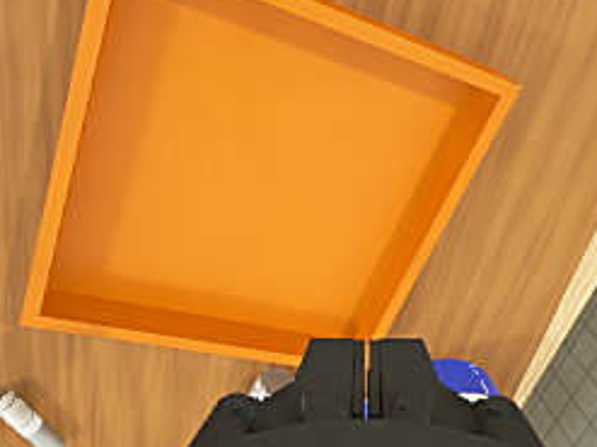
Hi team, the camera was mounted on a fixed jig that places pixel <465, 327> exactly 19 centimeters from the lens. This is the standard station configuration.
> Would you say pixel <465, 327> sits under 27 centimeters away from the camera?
yes
